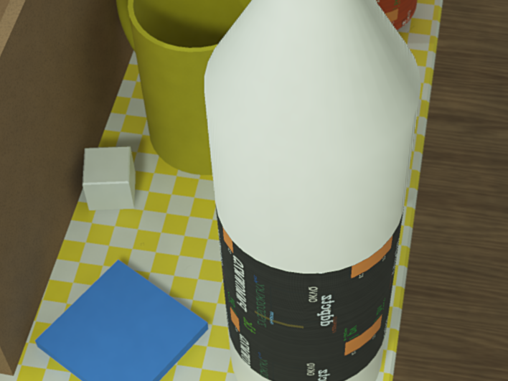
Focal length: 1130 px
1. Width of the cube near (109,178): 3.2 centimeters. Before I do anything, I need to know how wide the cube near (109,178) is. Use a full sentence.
The cube near (109,178) measures 3.2 centimeters across.
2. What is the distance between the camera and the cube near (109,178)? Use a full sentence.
The depth at the cube near (109,178) is 69.2 centimeters.
